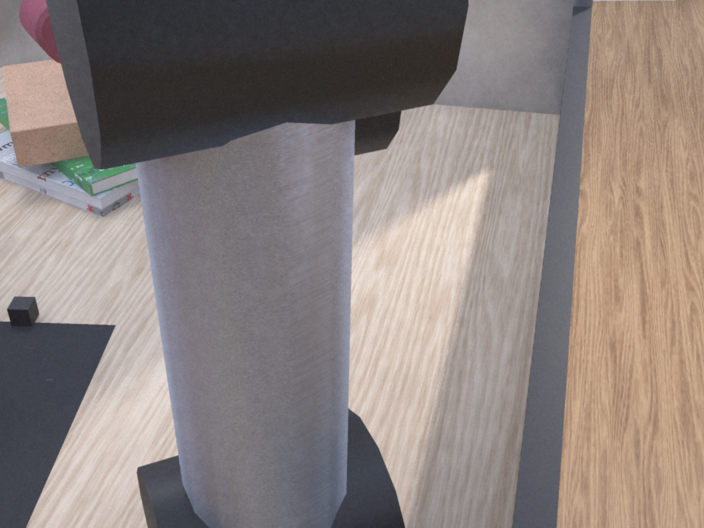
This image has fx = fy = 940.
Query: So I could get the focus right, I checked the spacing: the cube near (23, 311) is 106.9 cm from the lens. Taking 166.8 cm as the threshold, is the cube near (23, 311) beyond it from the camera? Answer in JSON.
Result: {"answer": false}
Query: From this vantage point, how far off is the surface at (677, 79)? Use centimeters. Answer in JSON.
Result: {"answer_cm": 417.9}
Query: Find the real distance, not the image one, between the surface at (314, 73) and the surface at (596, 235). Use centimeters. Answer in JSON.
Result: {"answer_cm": 287.7}
